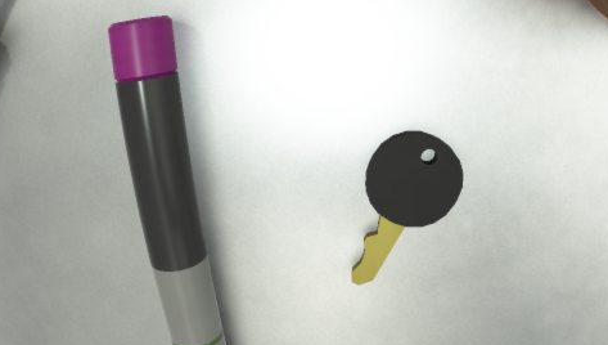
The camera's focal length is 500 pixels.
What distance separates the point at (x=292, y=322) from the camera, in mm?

Measured from the camera, the point at (x=292, y=322) is 142 millimeters away.

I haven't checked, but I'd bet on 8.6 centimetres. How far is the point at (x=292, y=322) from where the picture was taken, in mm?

The camera is separated from the point at (x=292, y=322) by 142 millimeters.

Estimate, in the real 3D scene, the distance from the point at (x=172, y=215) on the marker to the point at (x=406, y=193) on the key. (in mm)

A string stretched from the point at (x=172, y=215) on the marker to the point at (x=406, y=193) on the key would measure 58 millimeters.

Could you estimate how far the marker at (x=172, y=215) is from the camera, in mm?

Along the camera's viewing axis, the marker at (x=172, y=215) is 118 millimeters out.

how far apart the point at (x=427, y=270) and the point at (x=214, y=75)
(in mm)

The distance from the point at (x=427, y=270) to the point at (x=214, y=75) is 78 millimeters.

